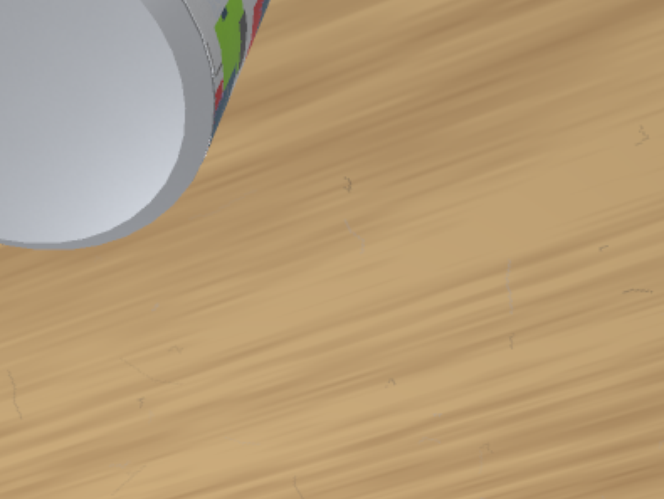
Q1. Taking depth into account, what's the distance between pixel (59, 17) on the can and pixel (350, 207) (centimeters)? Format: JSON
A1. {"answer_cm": 16.5}

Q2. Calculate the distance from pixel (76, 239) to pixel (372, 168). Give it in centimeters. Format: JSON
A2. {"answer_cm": 14}

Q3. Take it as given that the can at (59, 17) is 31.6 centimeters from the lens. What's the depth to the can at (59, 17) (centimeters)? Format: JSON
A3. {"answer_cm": 31.6}

